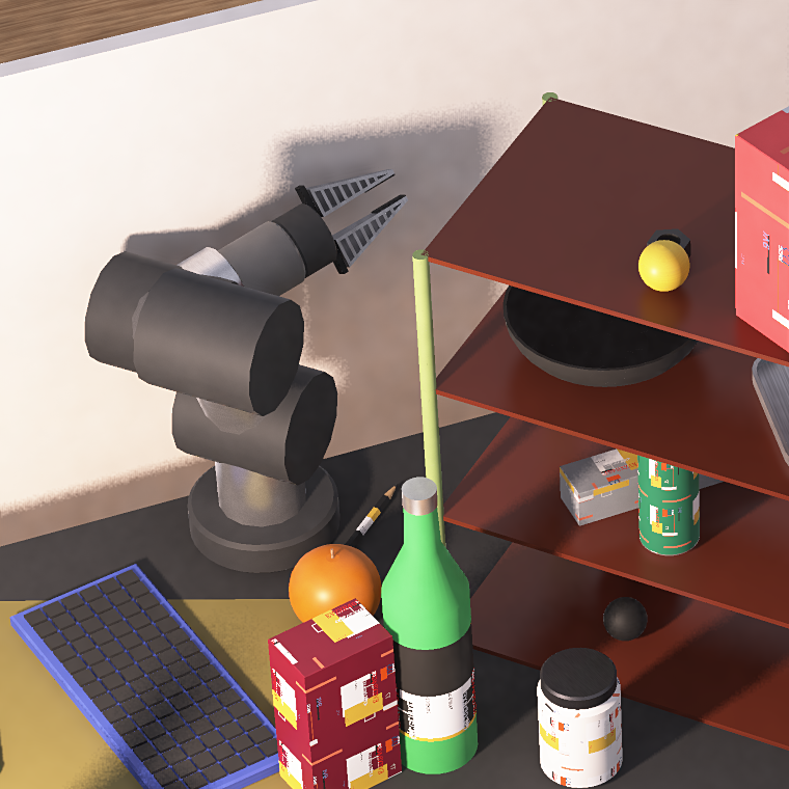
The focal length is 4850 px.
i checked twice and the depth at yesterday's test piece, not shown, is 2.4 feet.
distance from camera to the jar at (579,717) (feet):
13.7
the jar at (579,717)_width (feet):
0.2
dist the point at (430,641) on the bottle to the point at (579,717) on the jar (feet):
0.5
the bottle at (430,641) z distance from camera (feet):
13.6
